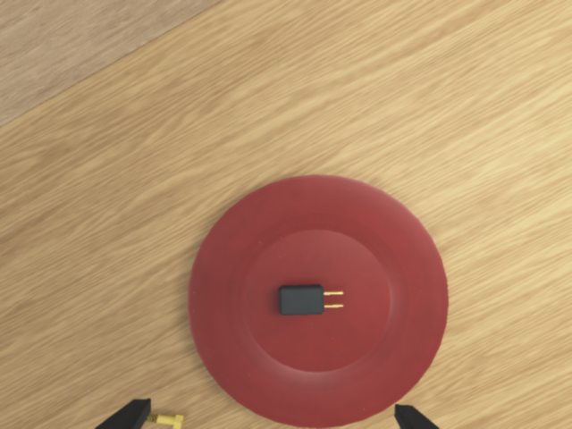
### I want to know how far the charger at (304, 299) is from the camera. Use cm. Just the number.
35.9

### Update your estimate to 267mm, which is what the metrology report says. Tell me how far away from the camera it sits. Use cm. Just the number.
26.7

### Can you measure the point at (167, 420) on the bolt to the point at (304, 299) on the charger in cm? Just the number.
14.1

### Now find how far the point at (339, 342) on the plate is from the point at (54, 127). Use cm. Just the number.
26

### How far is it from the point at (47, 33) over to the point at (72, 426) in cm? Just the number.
84.1

